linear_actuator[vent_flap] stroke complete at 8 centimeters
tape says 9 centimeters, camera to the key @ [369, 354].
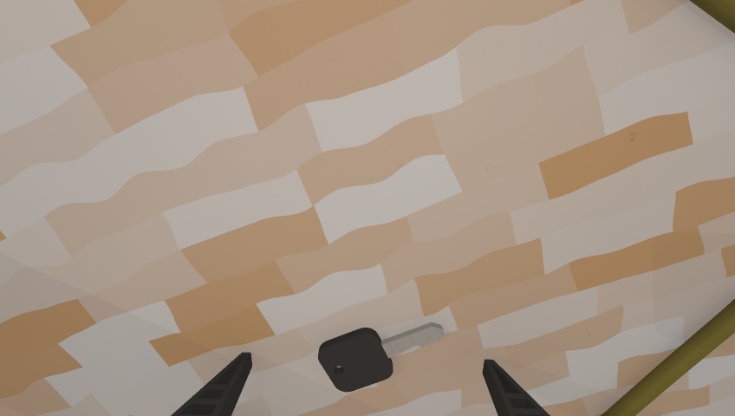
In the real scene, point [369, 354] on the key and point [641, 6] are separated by 10 centimeters, point to point.
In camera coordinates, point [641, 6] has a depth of 6 centimeters.
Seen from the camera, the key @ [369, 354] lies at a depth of 9 centimeters.
